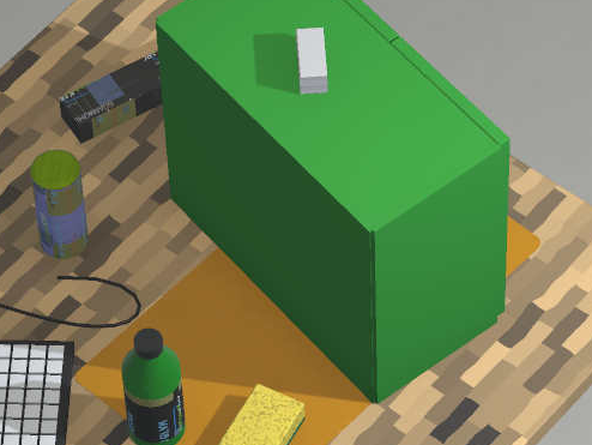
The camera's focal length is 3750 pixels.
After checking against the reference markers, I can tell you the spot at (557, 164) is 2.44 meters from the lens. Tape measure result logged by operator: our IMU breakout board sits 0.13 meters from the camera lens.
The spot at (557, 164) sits 2.44 meters from the camera.
